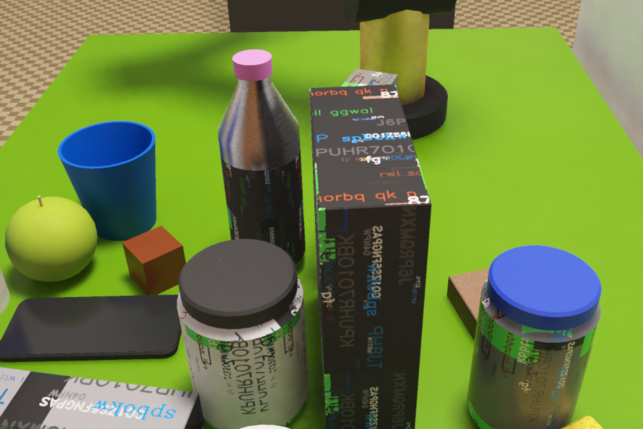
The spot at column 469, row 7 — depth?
3349 mm
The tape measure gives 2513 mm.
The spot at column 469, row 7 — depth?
2513 mm
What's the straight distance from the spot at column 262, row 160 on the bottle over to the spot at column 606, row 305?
237 mm
